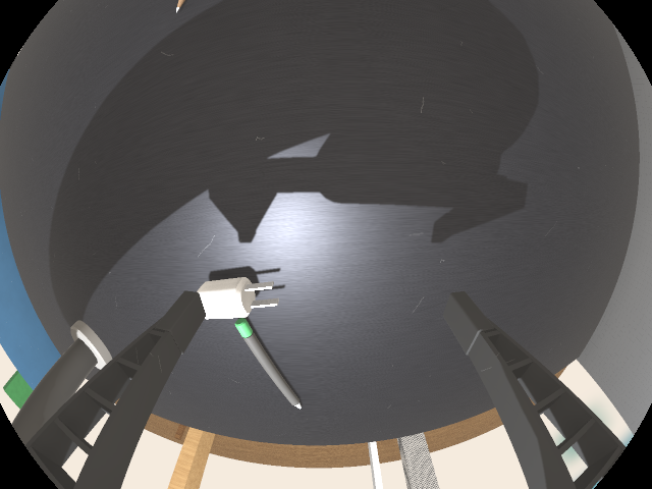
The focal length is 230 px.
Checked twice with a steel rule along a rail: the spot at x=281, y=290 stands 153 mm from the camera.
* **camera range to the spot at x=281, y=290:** 153 mm
